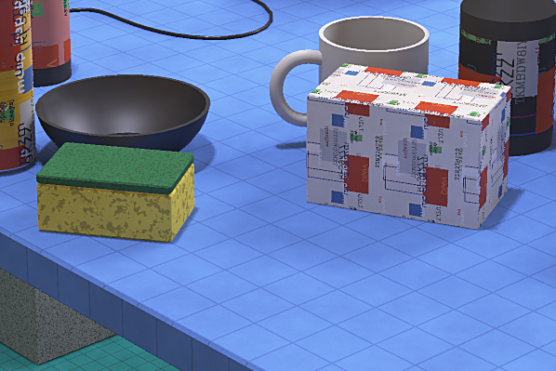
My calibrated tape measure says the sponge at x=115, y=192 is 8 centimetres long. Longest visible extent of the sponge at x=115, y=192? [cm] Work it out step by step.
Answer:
True size = 8.0 cm, as given
Answer: 8.0 cm
